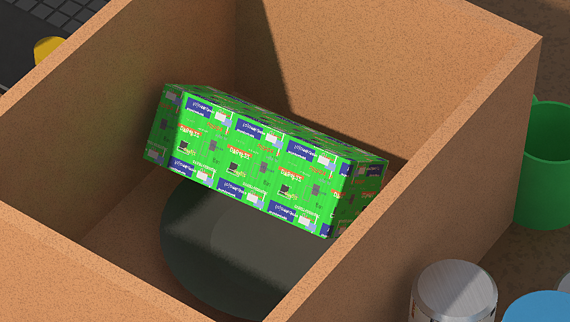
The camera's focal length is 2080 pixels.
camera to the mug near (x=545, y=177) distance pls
1.75 m
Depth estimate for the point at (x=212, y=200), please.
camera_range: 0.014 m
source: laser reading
I think there's been a mix-up: it looks like 1.79 m, not 0.014 m.
